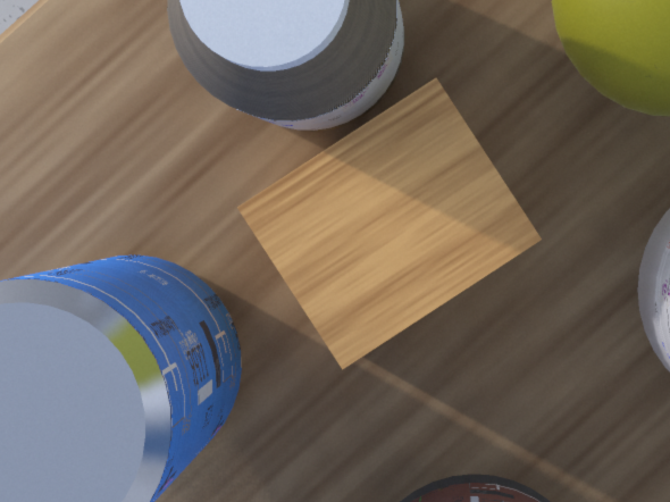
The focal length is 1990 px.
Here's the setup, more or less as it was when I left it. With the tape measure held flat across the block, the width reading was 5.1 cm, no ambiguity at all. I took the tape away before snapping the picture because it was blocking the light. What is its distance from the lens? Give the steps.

True span = 5.1 cm (from the question)
Endpoints: (289, 288), (489, 158)
Apparent span = sqrt((489 - 289)^2 + (288 - 158)^2) = 239 px
Distance from the camera = focal length * true span / apparent span = 1990 * 5.1 / 239 = 42.5 cm
